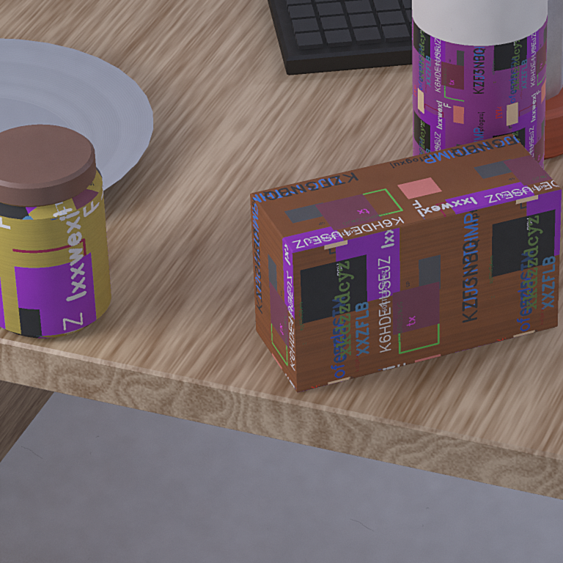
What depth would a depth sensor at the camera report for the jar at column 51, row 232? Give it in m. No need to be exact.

1.5 meters.

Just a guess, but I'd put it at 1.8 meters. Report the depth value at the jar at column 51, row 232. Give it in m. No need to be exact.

1.5 meters.

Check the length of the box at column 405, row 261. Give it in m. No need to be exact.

0.2 meters.

